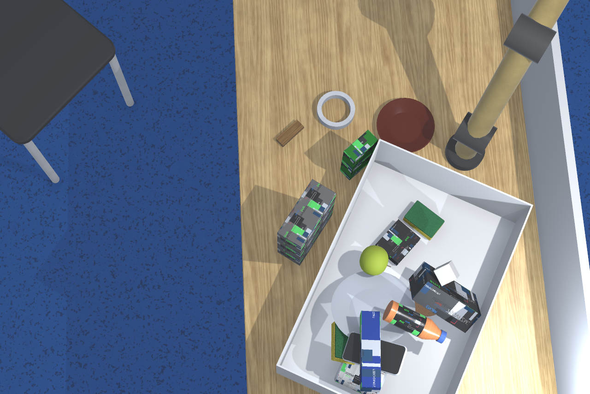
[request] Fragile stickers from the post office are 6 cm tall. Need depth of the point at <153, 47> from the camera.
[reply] 363 cm
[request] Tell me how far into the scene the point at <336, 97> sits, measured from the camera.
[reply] 262 cm
